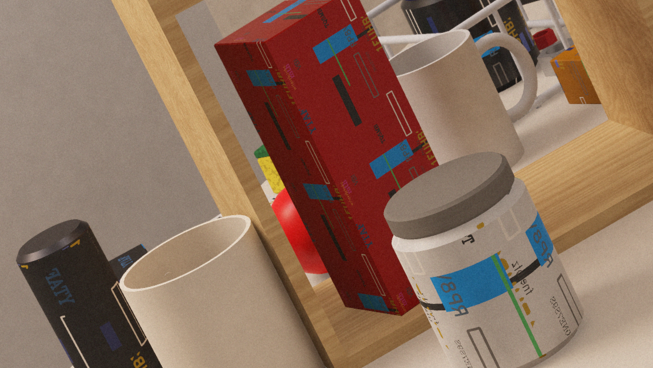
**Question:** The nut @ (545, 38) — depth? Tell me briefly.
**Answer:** Estimated at 1.85 m.

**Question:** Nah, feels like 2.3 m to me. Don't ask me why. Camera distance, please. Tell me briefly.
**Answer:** It's 1.85 m away.

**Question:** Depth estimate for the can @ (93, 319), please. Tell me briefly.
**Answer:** It's about 1.46 m away.

